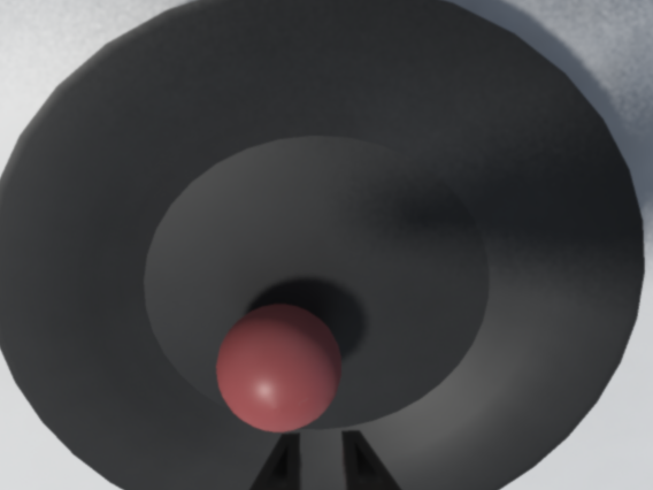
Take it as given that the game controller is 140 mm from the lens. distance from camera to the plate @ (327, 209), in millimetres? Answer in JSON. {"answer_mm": 206}
